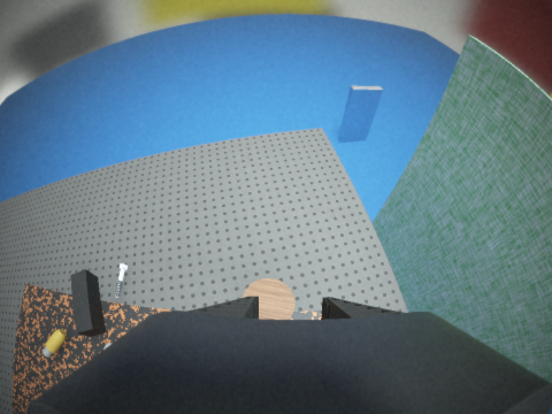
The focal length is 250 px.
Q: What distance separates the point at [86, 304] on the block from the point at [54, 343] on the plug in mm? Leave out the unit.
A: 79
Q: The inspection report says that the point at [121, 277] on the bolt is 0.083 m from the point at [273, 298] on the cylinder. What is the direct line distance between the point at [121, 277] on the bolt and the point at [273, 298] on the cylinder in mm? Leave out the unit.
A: 83
